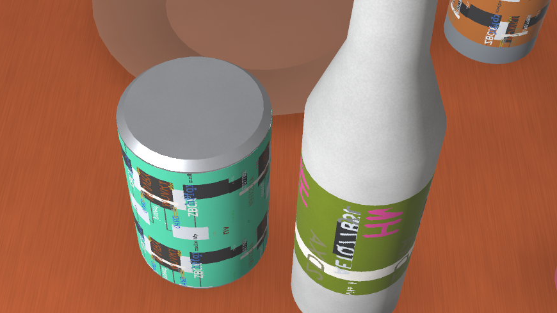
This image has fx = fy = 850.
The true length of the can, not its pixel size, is 12.5 cm.
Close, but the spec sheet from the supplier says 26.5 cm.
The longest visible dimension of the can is 26.5 cm.
